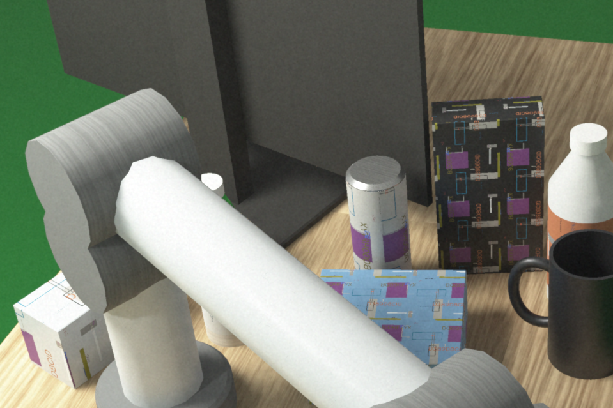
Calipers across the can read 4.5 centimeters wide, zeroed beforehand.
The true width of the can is 4.5 centimeters.
